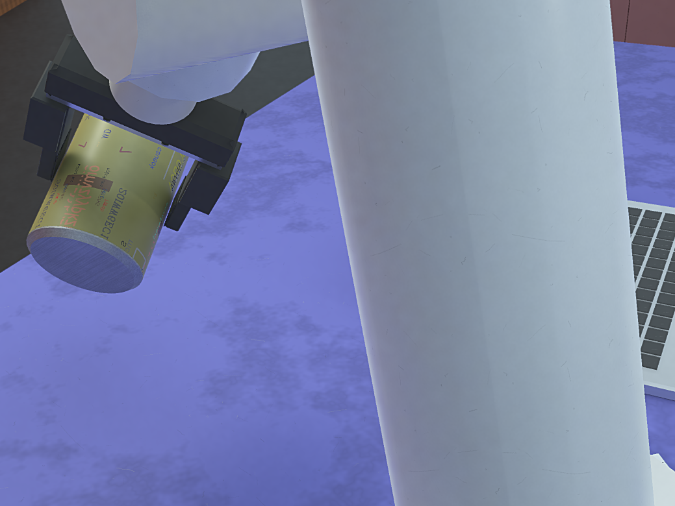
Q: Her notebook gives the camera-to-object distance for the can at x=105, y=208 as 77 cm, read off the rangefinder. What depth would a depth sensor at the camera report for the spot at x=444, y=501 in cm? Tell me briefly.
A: The spot at x=444, y=501 is at a depth of 36.2 cm.
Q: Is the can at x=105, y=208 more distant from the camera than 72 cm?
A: Yes
